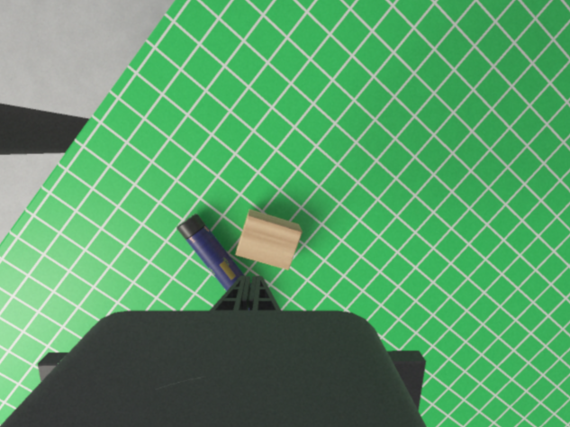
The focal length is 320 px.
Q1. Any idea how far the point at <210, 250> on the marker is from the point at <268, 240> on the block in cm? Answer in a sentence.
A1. The Euclidean distance from the point at <210, 250> on the marker to the point at <268, 240> on the block measures 4 cm.

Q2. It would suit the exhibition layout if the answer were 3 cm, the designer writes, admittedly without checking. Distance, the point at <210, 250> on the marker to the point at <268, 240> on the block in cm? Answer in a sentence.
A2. A string stretched from the point at <210, 250> on the marker to the point at <268, 240> on the block would measure 4 cm.

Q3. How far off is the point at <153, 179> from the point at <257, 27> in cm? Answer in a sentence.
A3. The 3D distance between the point at <257, 27> and the point at <153, 179> comes to 13 cm.

